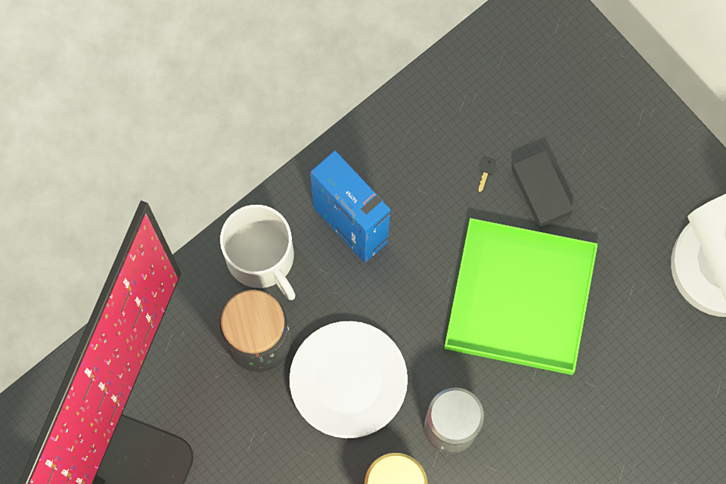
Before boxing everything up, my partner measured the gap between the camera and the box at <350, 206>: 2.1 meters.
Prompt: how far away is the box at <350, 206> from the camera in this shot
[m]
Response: The answer is 2.1 meters.

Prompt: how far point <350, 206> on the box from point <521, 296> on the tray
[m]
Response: Straight line: 0.3 meters.

